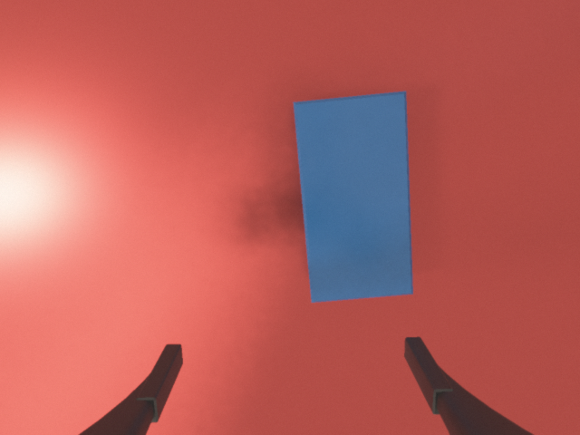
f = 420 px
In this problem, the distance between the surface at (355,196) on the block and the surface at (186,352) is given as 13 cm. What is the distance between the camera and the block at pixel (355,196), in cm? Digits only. 18.7
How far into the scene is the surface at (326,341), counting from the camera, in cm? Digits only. 23.1
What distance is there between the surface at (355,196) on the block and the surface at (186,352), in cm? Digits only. 13
